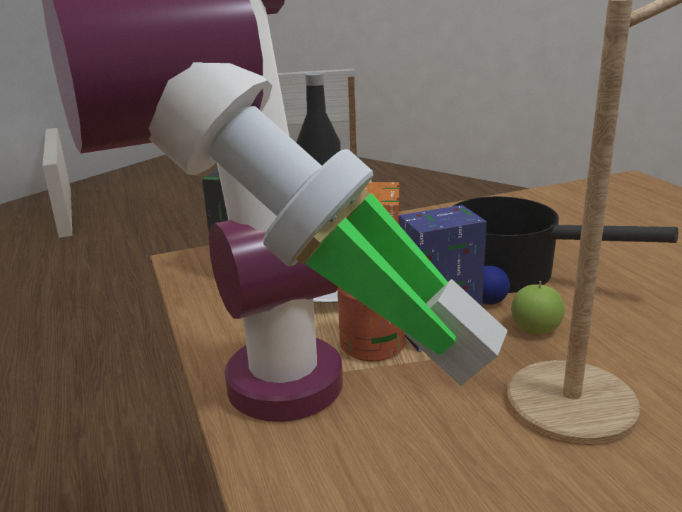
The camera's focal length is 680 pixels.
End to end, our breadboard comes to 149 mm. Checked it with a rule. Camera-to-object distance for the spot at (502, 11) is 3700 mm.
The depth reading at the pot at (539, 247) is 1005 mm.
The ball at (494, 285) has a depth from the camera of 963 mm.
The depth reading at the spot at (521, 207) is 1129 mm.
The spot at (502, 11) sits 3700 mm from the camera.
